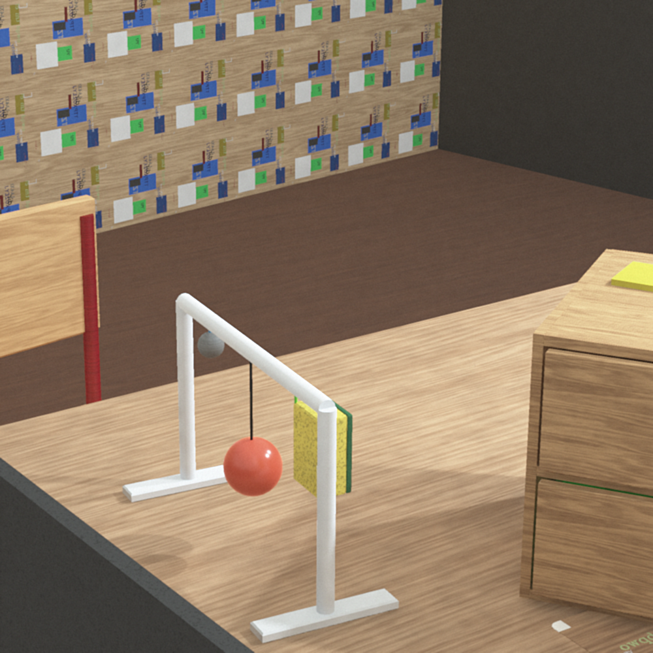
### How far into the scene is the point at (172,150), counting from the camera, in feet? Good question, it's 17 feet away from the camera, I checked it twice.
17 feet

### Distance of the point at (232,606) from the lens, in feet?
about 5 feet

